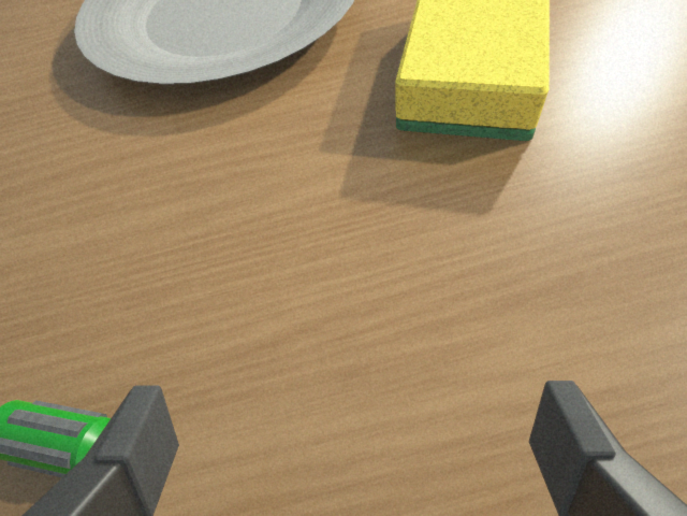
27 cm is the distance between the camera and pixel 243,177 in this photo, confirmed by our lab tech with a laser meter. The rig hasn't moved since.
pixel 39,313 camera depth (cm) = 23.4
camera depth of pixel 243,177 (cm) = 27
